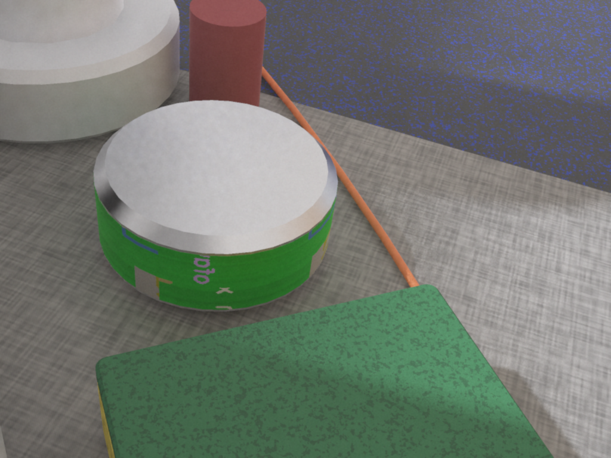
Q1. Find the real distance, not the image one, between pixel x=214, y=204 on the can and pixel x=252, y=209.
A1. It comes to 1.2 centimeters.

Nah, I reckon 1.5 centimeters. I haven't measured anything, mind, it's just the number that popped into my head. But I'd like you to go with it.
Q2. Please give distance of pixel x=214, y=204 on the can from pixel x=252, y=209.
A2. ~1.2 centimeters

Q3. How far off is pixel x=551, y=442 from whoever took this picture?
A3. I'd estimate 23 centimeters.

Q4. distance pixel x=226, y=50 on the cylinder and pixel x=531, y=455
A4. 20.5 centimeters

